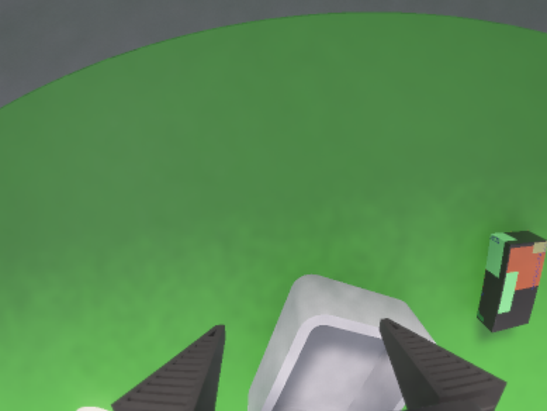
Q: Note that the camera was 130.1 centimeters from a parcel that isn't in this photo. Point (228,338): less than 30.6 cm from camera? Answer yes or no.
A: Yes.
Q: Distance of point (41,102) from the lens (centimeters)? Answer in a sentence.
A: It's 21.4 cm away.
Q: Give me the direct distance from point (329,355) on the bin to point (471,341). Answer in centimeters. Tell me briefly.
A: Around 15.2 cm, point to point.
